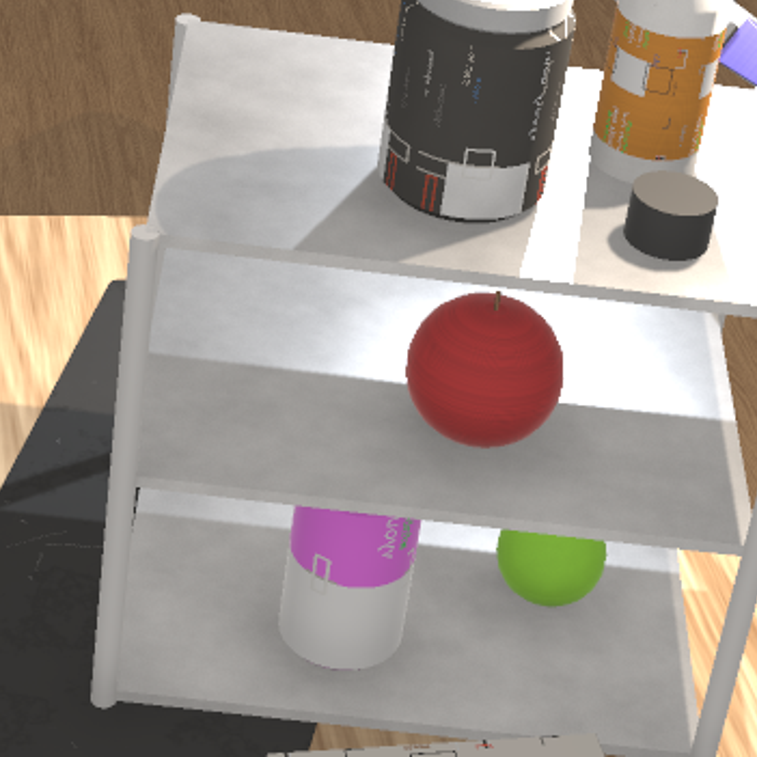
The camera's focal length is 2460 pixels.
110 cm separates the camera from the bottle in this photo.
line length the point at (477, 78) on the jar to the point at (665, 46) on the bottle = 10 cm
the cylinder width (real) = 4 cm
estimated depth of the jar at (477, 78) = 104 cm
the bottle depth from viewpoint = 110 cm
